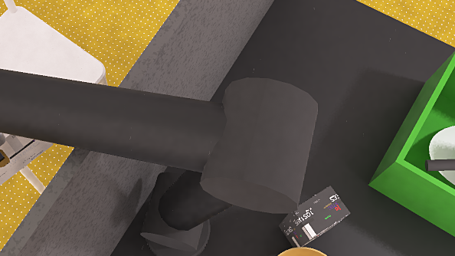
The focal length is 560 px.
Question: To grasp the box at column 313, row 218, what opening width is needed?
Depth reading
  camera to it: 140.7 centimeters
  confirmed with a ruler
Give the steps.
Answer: Depth = 140.7 cm (as stated)
Edge pixels: (303, 202), (323, 232)
Size in pixels = sqrt((323 - 303)^2 + (232 - 202)^2) = 36 px
True size = depth * size in pixels / focal length = 140.7 * 36 / 560 = 9.0 cm
